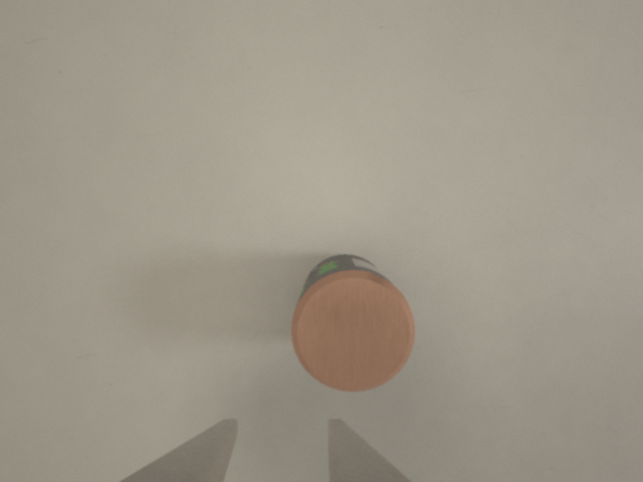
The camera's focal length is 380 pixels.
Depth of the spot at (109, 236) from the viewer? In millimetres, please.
Approximately 331 mm.

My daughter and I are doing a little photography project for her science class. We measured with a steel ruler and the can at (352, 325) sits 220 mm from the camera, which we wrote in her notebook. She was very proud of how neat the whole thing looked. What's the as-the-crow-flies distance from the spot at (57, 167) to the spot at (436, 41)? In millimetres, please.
Straight line: 342 mm.

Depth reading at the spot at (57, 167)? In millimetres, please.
That's 328 mm.

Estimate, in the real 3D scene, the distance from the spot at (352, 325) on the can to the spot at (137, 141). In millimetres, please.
I get 247 mm.

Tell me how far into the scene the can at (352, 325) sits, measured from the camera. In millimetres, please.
That's 220 mm.

